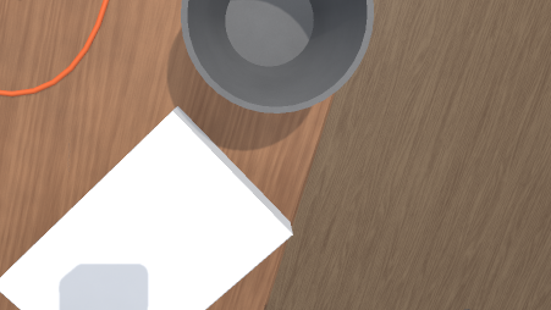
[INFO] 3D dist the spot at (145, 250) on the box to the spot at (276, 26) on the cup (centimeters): 16.4
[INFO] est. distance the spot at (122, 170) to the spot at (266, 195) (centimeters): 9.7
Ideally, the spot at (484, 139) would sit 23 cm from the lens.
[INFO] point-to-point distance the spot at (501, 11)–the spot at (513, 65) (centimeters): 10.3
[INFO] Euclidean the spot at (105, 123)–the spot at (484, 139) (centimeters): 91.8
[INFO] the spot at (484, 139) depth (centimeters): 111.8
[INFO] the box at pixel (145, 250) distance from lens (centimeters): 35.2
